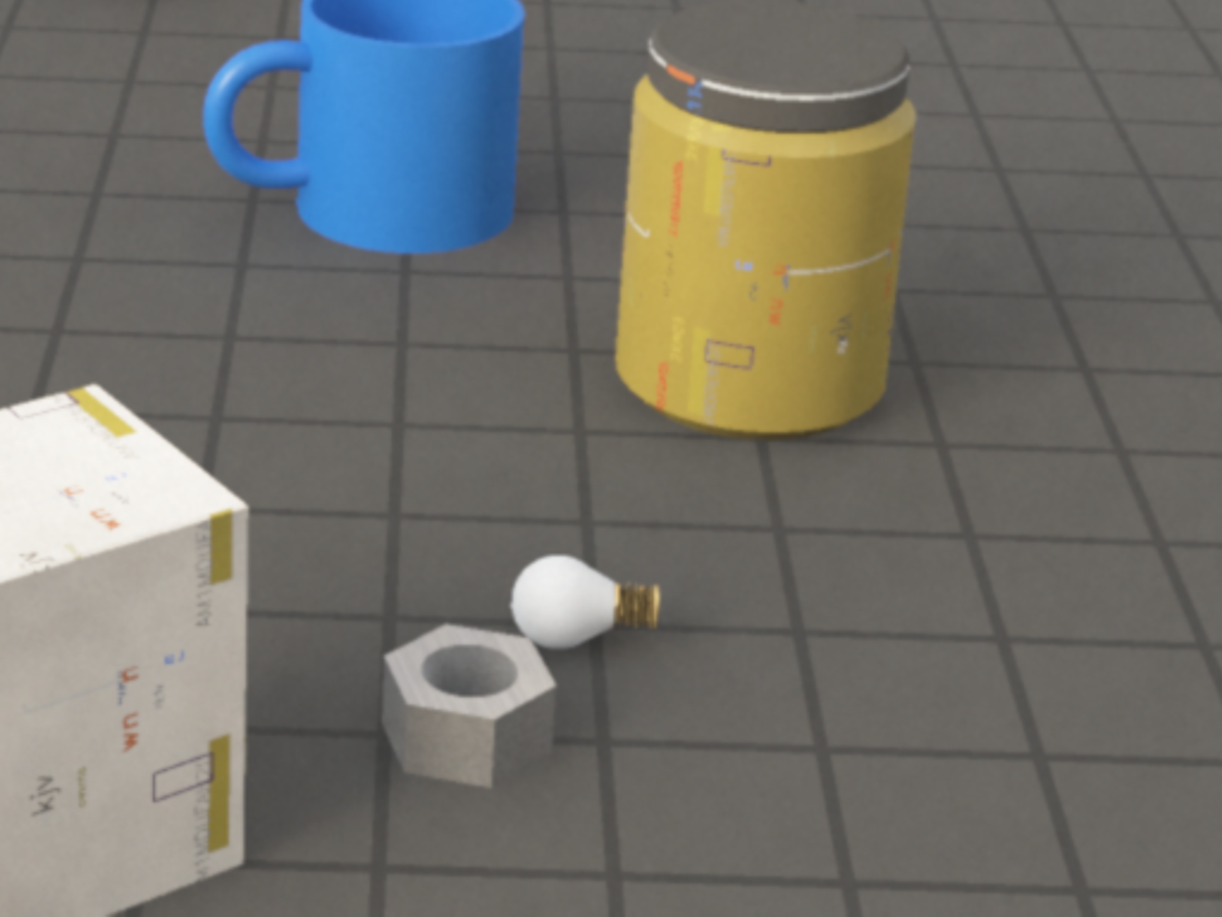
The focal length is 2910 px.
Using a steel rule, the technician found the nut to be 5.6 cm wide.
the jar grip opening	11 cm
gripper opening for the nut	5.6 cm
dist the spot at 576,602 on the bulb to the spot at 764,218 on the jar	19.6 cm
